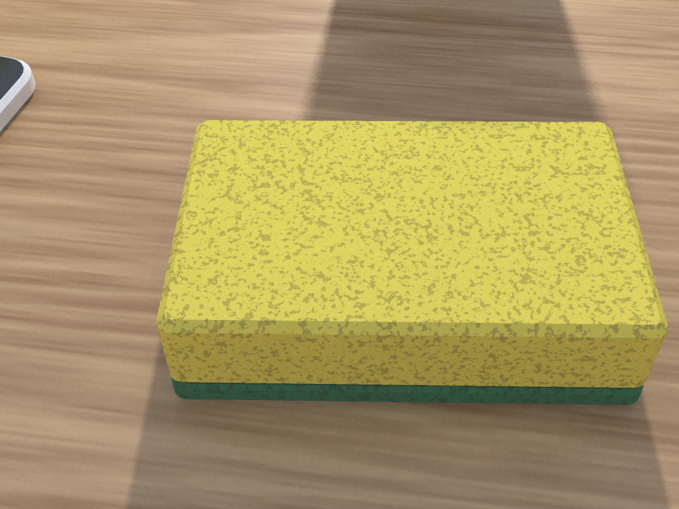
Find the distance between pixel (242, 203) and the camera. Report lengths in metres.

0.211 meters

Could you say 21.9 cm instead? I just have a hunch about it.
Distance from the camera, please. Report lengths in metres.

0.211 meters

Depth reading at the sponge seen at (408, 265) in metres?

0.197 meters

